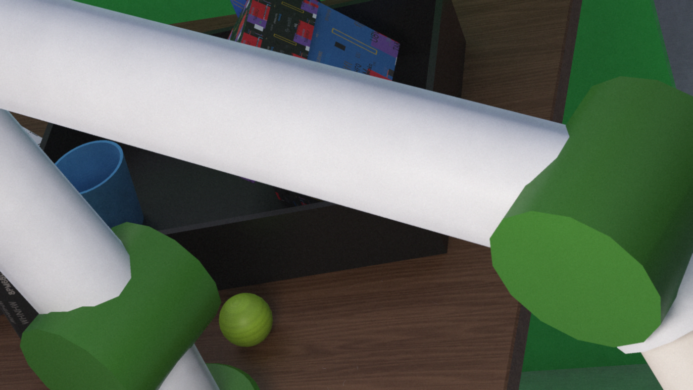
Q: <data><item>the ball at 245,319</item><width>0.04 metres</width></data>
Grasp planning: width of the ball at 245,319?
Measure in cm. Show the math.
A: True span = 4.0 cm (from the question)
So the width is 4.0 cm.
